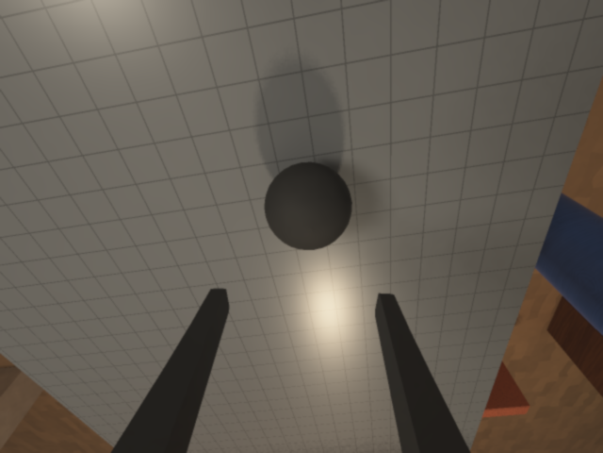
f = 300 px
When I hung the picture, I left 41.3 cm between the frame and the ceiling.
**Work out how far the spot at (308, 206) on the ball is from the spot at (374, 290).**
14.4 cm

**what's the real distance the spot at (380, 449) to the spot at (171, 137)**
52.9 cm

